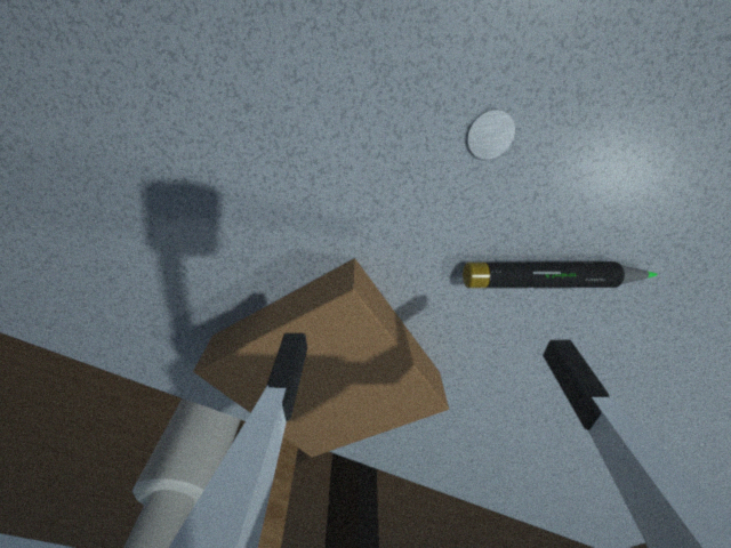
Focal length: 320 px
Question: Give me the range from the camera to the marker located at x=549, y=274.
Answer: It's roughly 20.9 cm from the lens.

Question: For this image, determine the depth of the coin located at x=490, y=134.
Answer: That's 17.5 cm.

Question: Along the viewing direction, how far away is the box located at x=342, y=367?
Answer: Roughly 22.6 cm.

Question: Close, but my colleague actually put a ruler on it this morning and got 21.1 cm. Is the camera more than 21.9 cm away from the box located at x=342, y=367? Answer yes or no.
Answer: no

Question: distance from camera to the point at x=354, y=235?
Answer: The camera is 19.7 cm from the point at x=354, y=235.

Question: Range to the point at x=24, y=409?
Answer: Depth: 161.9 cm.

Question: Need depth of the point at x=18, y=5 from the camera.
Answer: The camera is 13.6 cm from the point at x=18, y=5.

